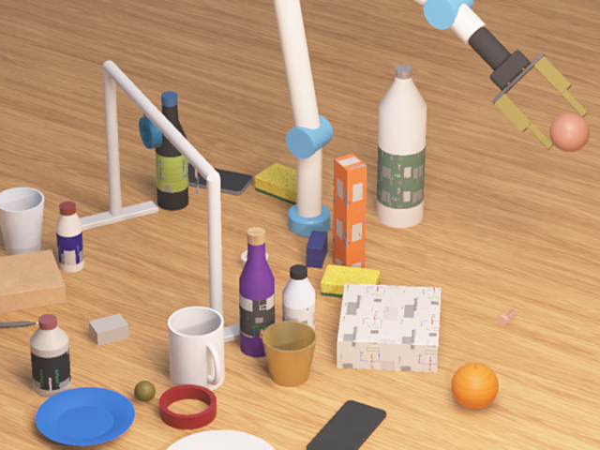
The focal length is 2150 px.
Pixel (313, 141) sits 3.88 m from the camera.
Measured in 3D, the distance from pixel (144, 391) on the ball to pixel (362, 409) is 0.36 m.
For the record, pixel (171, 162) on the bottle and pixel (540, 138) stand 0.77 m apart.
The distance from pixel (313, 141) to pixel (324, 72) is 0.71 m.
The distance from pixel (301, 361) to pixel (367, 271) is 0.34 m.
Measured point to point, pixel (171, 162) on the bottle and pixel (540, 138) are 0.77 m apart.
